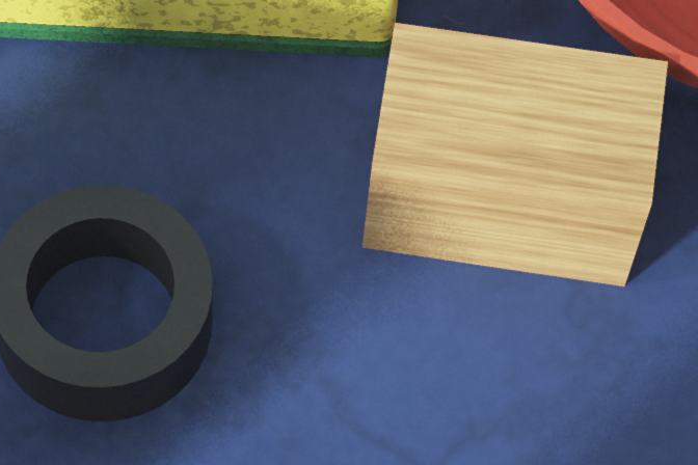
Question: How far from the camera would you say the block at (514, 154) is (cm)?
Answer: 57 centimetres

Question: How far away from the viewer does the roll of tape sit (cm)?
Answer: 60 centimetres

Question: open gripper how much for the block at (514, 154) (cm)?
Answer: 6 centimetres

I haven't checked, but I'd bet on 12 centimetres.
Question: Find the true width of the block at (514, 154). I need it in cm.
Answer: 6 centimetres

